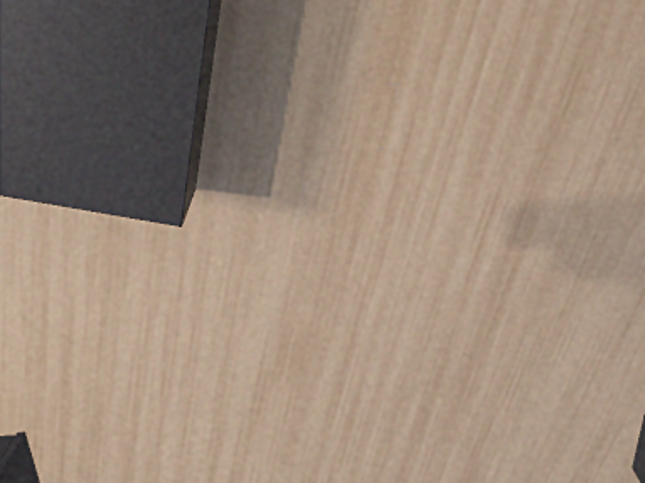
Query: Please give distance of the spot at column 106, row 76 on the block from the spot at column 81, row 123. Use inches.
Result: around 0.7 inches
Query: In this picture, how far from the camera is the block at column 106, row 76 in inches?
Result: around 7.7 inches
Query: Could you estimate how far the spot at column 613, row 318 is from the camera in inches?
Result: around 10.9 inches
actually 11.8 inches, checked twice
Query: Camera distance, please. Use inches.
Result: 11.8 inches
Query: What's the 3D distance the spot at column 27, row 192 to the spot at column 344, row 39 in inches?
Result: around 4.8 inches
